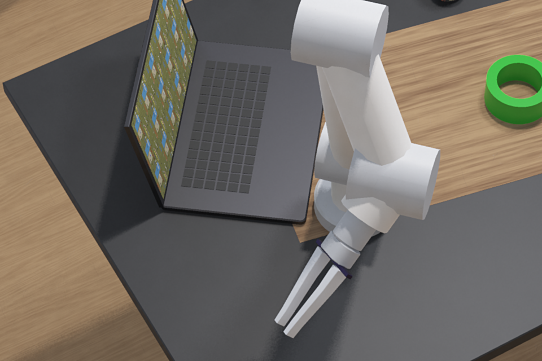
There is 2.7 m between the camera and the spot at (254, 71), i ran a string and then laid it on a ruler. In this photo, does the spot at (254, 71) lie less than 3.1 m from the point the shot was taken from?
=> yes
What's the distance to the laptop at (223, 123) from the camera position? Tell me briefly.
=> 2.6 m from the camera.
